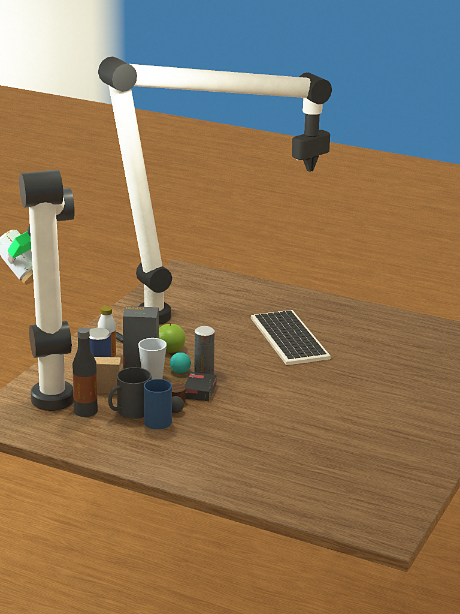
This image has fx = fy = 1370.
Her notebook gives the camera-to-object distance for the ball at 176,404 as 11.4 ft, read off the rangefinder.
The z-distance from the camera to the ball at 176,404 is 11.4 ft.
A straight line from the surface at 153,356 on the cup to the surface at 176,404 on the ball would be 0.6 ft long.
